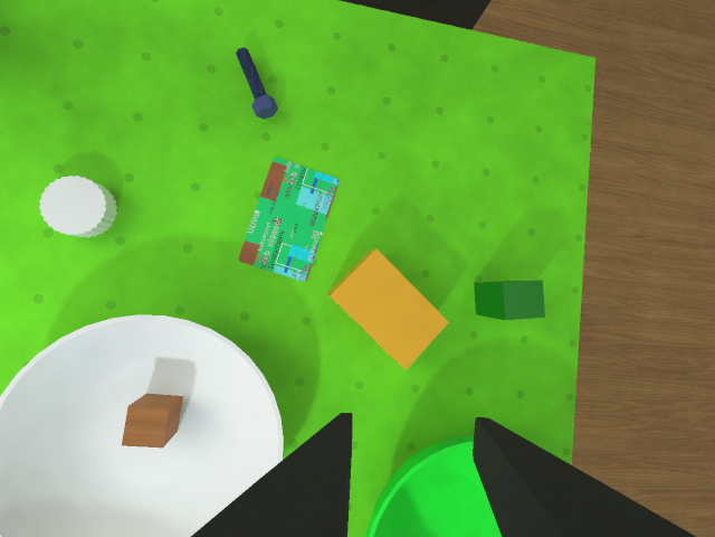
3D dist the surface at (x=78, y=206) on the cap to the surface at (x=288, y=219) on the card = 139 millimeters
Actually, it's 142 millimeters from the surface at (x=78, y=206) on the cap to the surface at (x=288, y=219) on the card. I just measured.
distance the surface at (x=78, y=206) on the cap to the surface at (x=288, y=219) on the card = 142 millimeters
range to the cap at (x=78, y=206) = 230 millimeters
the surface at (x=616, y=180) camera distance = 1301 millimeters
